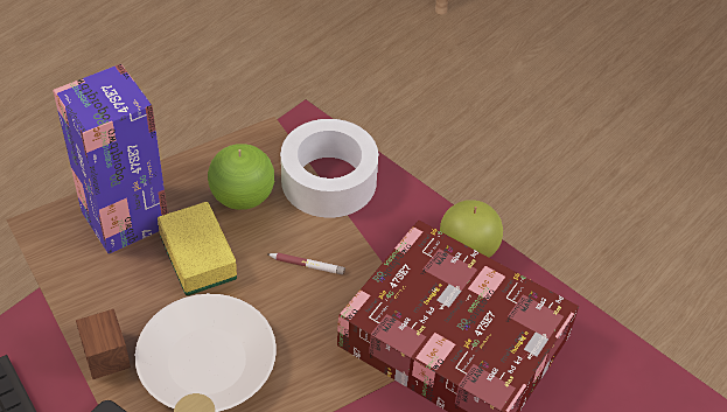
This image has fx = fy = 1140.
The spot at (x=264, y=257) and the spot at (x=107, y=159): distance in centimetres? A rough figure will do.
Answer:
Estimated: 22 cm.
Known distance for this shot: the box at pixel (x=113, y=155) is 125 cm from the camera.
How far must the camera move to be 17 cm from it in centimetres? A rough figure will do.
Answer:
It works out to 108 cm.
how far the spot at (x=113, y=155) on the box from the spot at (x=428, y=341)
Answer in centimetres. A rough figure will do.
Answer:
Straight line: 40 cm.
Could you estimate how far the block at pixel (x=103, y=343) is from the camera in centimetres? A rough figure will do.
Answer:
The camera is 123 cm from the block at pixel (x=103, y=343).
